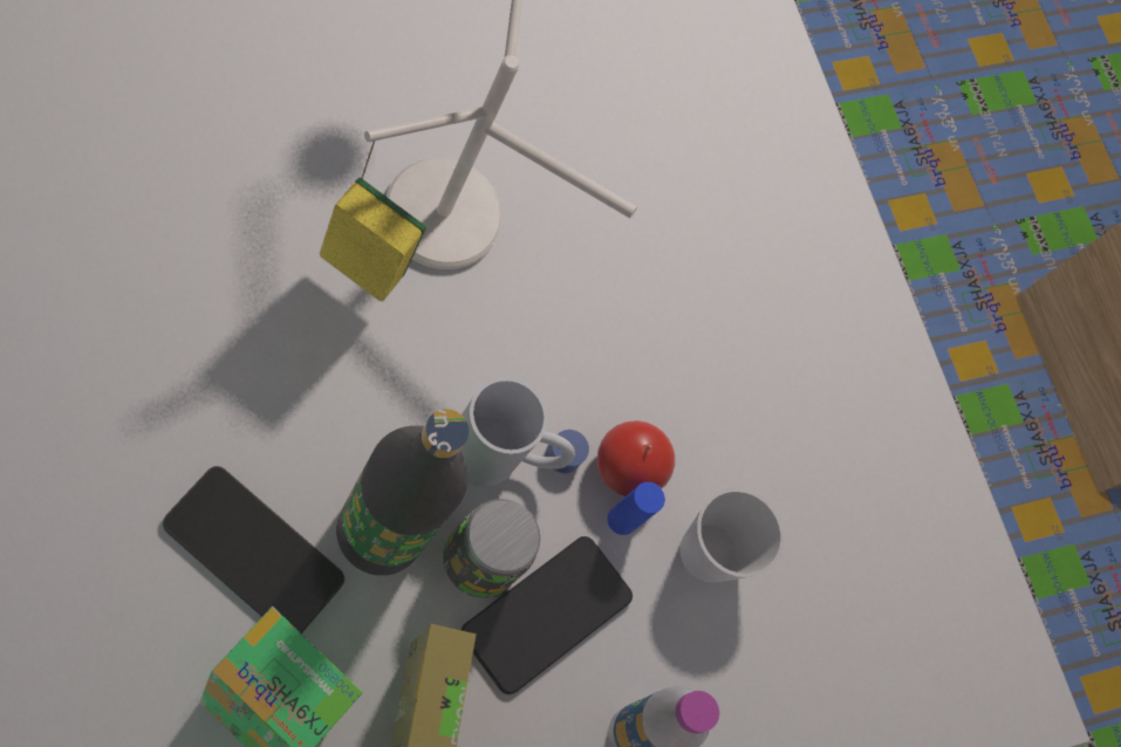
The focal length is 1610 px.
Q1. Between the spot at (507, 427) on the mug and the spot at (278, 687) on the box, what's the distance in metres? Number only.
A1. 0.364

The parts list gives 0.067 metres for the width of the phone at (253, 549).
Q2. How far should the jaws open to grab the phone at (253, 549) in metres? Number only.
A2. 0.067

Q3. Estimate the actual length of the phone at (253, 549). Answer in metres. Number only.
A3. 0.141

